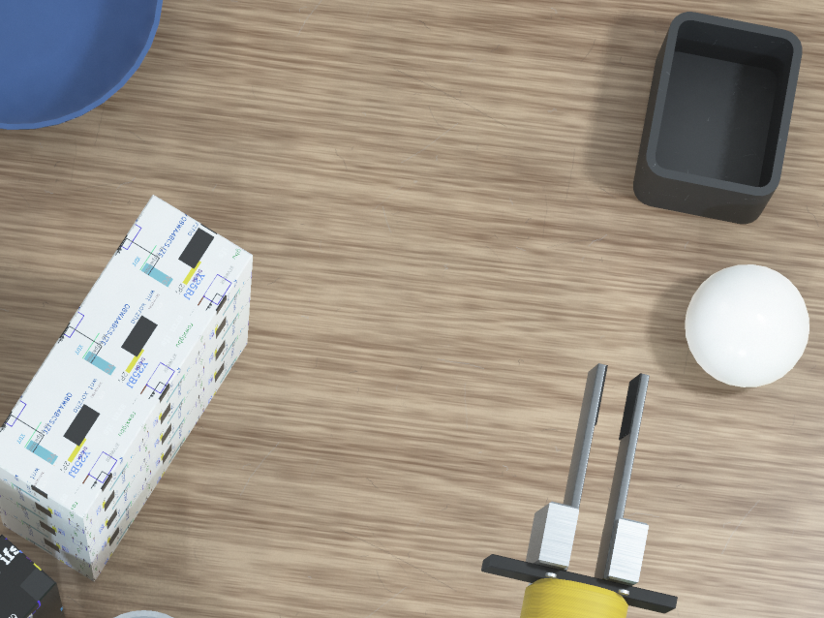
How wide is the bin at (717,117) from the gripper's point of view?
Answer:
0.08 metres.
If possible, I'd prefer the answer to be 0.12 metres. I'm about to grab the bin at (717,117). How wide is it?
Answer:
0.08 metres.
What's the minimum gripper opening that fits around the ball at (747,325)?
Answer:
0.07 metres.
